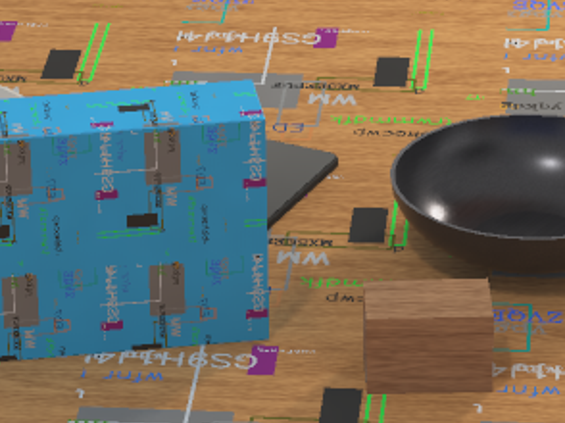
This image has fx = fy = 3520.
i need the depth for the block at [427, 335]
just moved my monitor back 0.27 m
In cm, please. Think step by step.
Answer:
Physical size ~ 8.1 cm
Opposite edges: (364, 336), (492, 336)
Size in pixels = 492 - 364 = 128 px
Depth = focal length * physical size / size in pixels = 3520 * 8.1 / 128 = 222.8 cm
